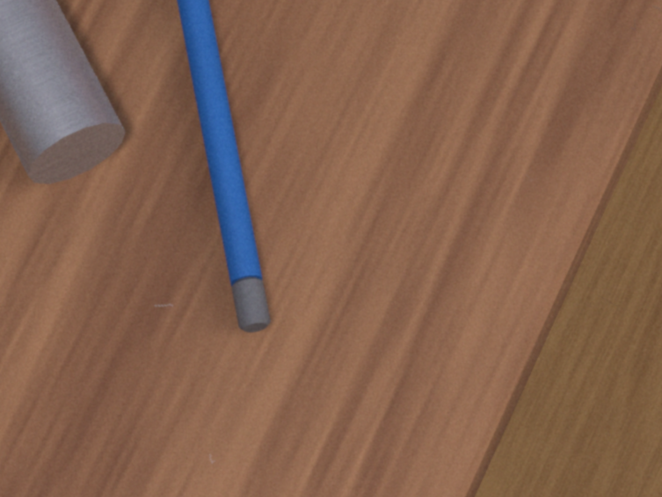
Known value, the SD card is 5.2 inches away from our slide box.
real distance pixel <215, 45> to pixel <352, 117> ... 1.6 inches
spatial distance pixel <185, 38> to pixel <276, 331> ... 3.2 inches
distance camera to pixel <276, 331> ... 38.7 inches
